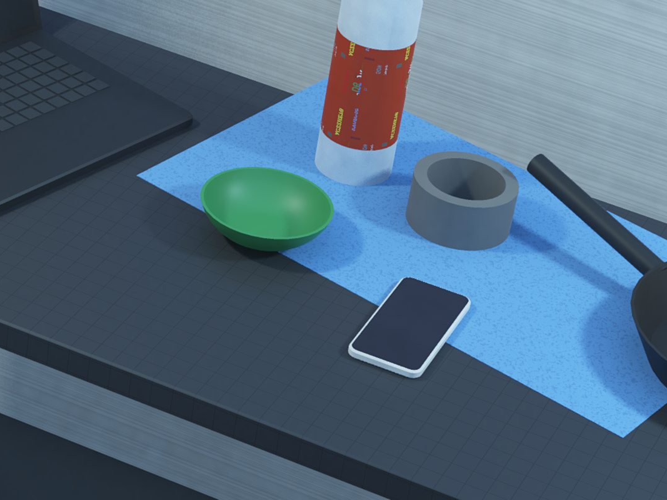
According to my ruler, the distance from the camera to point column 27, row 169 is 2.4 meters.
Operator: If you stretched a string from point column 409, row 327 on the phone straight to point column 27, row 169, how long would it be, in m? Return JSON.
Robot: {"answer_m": 0.4}
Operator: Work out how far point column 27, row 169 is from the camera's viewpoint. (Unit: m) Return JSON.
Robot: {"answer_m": 2.4}
